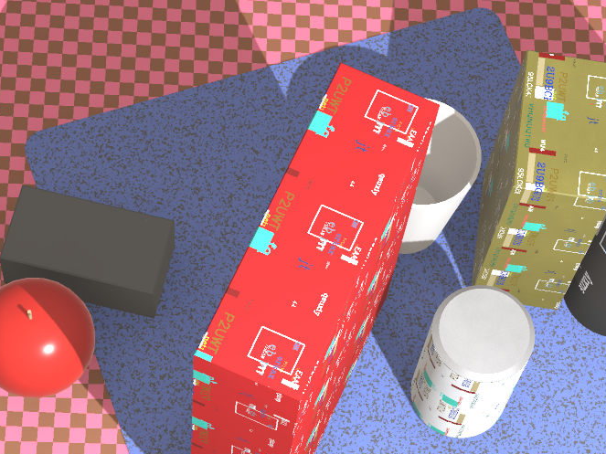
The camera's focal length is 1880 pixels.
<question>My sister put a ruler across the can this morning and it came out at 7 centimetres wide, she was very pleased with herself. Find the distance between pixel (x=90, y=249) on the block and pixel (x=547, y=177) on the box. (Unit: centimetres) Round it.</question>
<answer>35</answer>
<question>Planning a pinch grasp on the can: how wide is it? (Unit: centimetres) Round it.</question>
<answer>7</answer>
